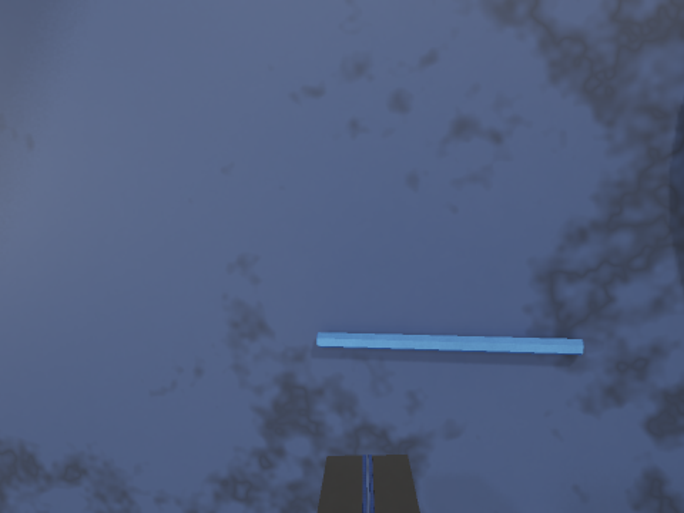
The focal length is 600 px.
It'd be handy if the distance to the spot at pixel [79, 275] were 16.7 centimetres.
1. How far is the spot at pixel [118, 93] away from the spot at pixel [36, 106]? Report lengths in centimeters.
3 cm.
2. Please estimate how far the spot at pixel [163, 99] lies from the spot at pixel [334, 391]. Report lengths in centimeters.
10.8 cm.
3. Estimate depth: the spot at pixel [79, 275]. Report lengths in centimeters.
20.8 cm.
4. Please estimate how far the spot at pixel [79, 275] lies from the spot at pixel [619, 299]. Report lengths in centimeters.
17.4 cm.
